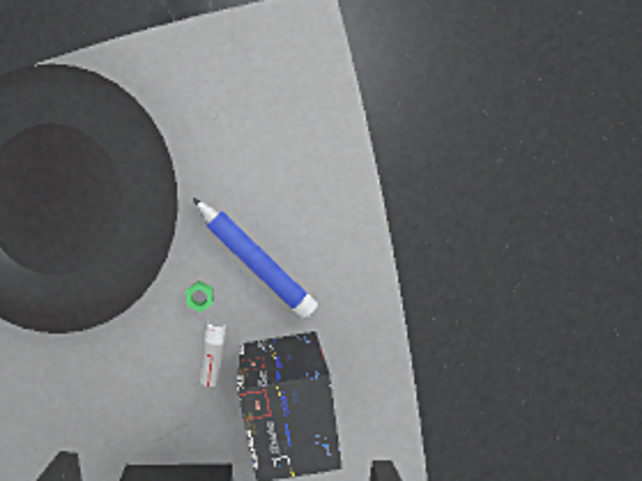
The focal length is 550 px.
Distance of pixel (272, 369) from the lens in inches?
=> Roughly 14 inches
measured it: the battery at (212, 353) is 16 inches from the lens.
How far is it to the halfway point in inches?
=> 8 inches
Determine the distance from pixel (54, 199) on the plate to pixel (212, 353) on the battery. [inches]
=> Roughly 6.8 inches
